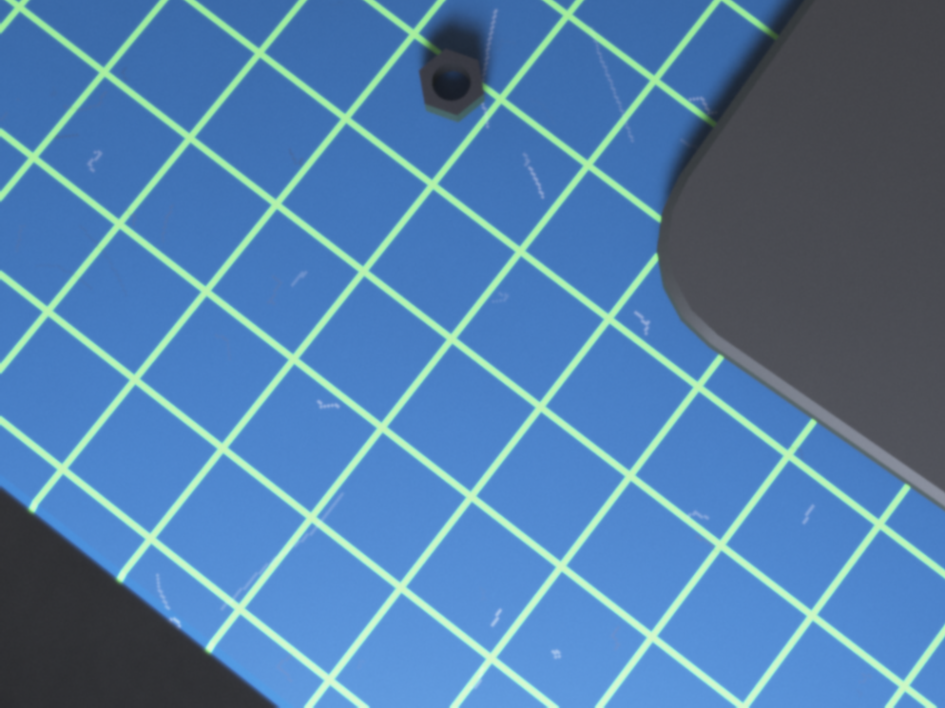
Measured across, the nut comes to 1.3 centimeters.
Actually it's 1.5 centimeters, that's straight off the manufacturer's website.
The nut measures 1.5 centimeters across.
